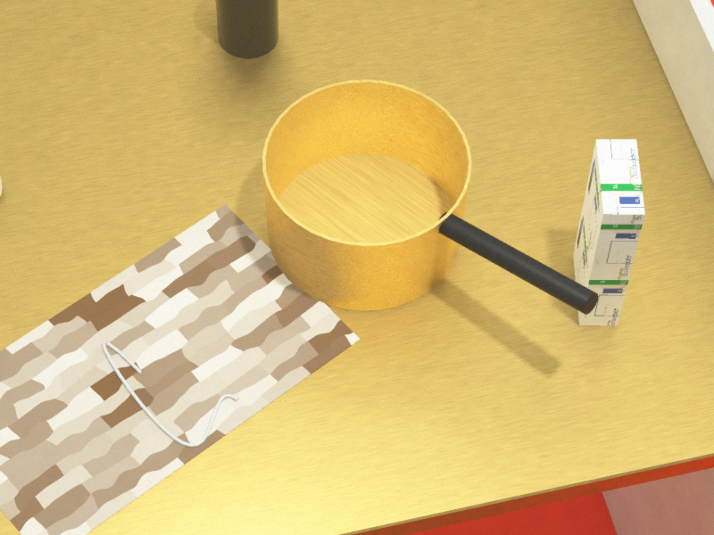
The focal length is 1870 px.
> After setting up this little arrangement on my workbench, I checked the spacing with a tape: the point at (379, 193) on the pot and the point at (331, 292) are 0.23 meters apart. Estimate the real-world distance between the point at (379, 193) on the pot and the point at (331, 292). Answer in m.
0.23 meters
